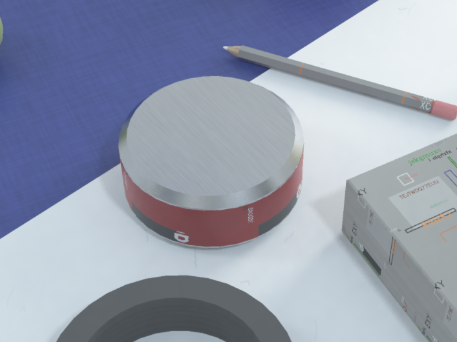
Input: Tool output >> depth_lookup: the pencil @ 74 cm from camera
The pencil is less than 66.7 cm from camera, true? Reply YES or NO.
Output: NO
